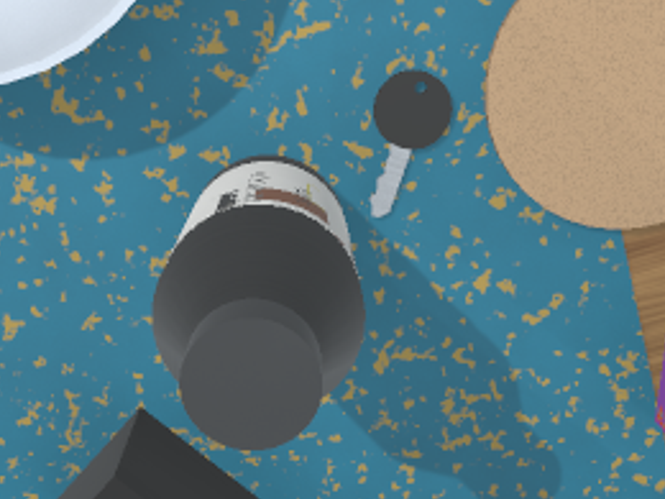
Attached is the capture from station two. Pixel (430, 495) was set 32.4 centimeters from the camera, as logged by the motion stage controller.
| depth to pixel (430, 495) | 32.4 centimeters |
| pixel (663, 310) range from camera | 31.2 centimeters |
